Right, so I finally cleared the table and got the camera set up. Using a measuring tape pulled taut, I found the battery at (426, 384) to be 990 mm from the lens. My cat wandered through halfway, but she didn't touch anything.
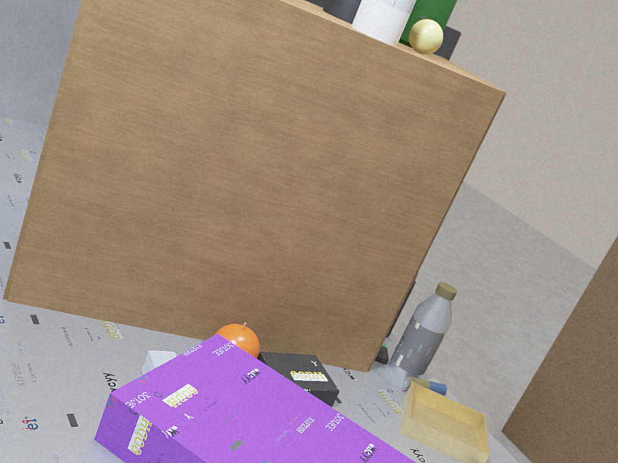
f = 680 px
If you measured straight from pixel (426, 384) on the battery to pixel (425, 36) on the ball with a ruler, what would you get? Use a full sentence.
Measured in 3D, the distance from pixel (426, 384) on the battery to pixel (425, 36) on the ball is 492 mm.
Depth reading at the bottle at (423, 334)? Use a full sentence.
The camera is separated from the bottle at (423, 334) by 983 mm.
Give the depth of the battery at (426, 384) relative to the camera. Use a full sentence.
The battery at (426, 384) has a depth from the camera of 990 mm.
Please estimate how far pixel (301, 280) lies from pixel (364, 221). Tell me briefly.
Straight-line distance, pixel (301, 280) to pixel (364, 221): 114 mm.
